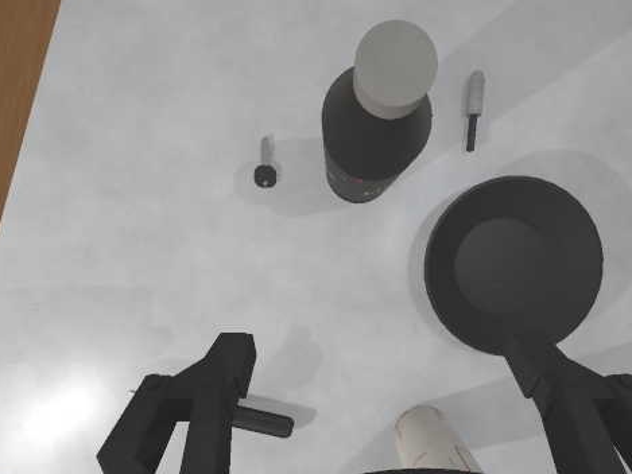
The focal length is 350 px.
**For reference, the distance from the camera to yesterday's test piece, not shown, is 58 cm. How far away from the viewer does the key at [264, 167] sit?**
30.9 cm

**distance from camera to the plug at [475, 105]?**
29.2 cm

